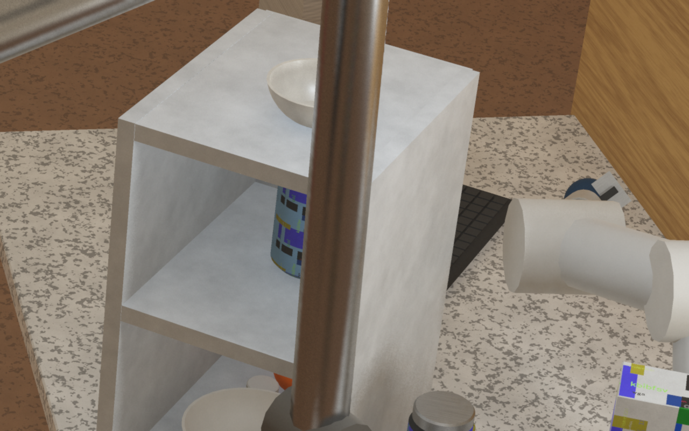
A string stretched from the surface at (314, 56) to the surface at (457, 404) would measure 0.37 m.
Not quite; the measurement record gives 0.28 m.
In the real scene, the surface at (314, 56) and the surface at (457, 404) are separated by 0.28 m, point to point.
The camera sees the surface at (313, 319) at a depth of 1.57 m.
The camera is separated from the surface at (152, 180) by 1.71 m.
